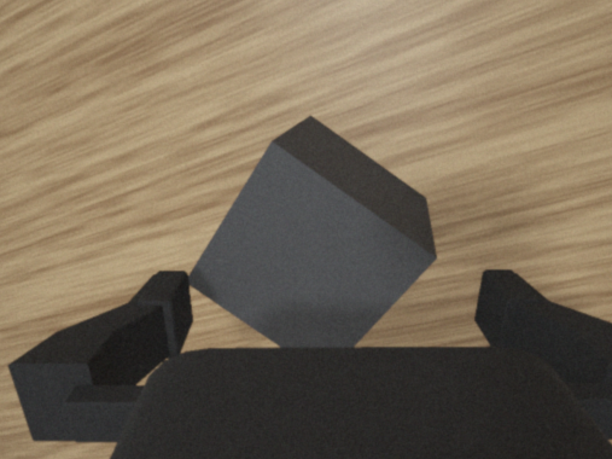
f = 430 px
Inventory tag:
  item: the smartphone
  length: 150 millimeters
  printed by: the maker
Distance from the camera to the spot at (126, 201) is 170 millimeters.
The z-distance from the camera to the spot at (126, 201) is 170 millimeters.
